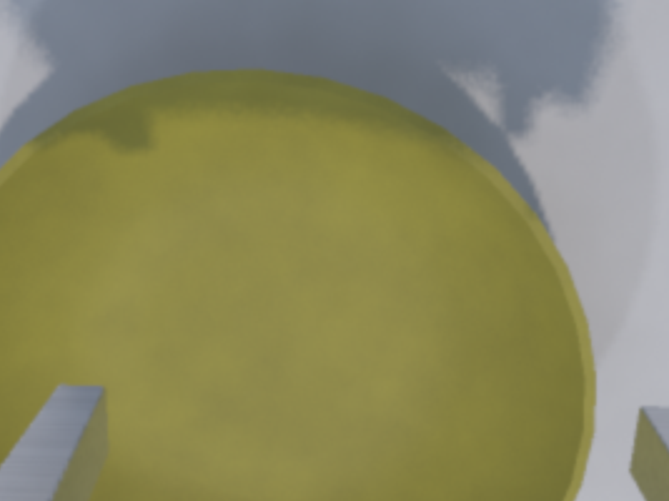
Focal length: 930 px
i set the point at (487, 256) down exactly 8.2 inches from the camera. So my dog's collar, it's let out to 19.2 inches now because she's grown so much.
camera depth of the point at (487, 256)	8.2 inches
